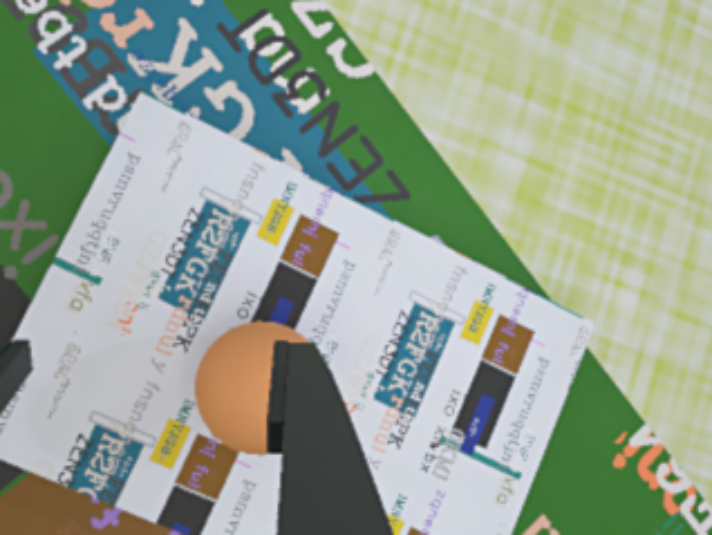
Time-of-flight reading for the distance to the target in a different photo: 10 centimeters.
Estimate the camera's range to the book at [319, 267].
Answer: 26.8 centimeters
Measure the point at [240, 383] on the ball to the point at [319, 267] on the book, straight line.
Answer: 6 centimeters
